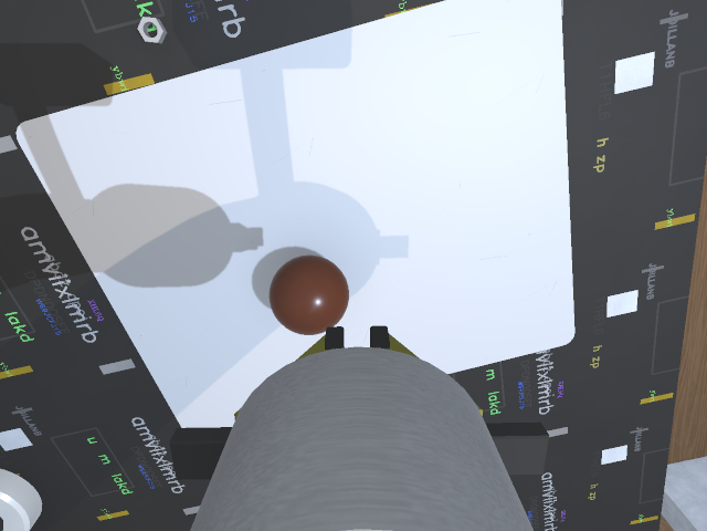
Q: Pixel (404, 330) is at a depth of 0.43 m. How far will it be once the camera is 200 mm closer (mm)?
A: 230 mm
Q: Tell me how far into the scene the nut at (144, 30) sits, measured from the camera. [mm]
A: 305 mm
